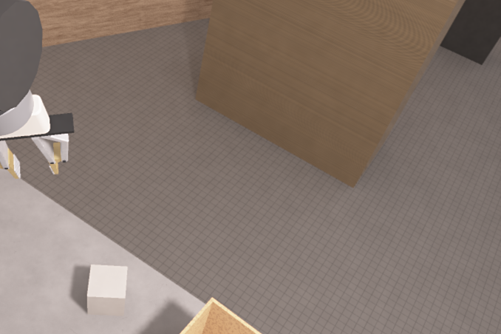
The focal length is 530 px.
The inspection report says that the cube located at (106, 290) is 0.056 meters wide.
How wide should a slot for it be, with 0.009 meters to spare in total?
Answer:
That would be 0.065 meters.
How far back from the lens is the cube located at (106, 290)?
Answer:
It's 0.814 meters away.
